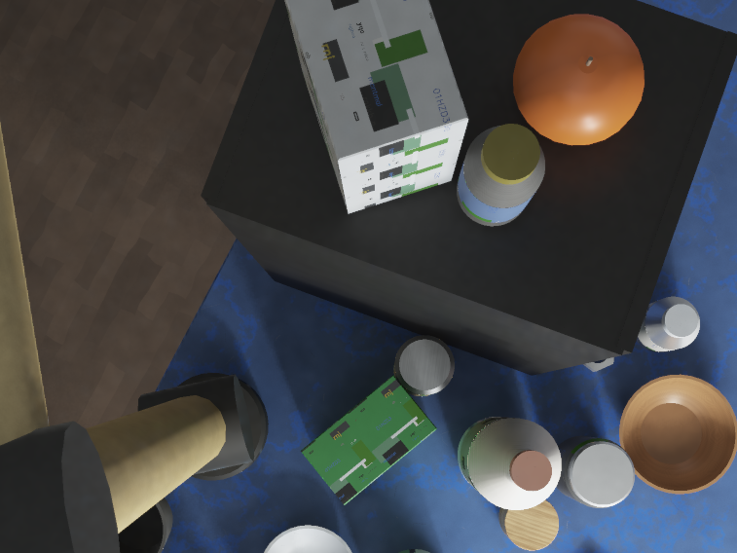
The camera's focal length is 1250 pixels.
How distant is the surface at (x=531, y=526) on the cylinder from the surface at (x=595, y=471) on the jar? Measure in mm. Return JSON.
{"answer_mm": 95}
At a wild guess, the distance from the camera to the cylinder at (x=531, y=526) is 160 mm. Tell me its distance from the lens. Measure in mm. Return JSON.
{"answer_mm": 1149}
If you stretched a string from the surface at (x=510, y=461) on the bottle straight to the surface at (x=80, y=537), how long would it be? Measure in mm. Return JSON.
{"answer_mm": 521}
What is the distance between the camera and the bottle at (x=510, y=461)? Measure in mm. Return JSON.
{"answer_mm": 945}
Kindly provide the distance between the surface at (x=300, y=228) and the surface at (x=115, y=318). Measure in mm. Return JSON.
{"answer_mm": 1345}
